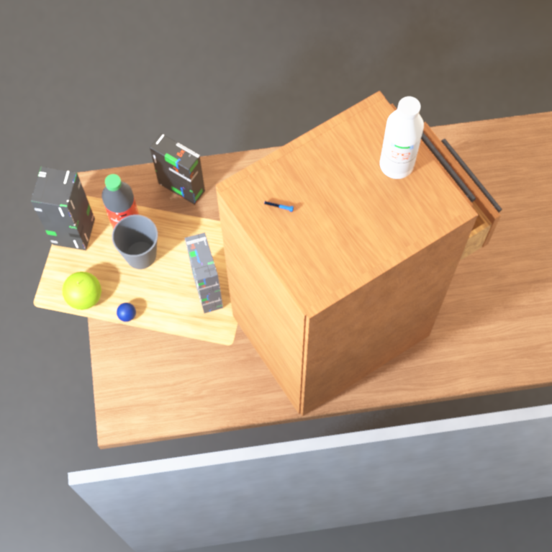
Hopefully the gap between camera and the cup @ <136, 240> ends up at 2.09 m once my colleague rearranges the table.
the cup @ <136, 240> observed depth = 2.18 m
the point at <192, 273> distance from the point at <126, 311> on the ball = 0.16 m
